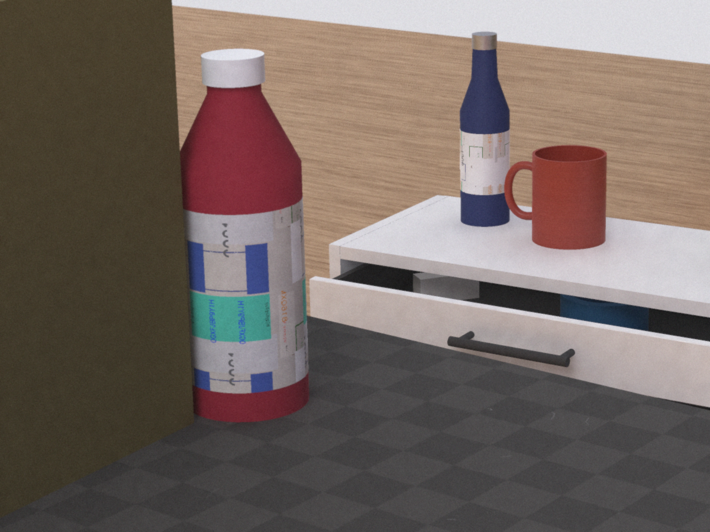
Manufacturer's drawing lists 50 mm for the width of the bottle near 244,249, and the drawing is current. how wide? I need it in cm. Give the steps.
True span = 5.0 cm (your figure)
So the width is 5.0 cm.
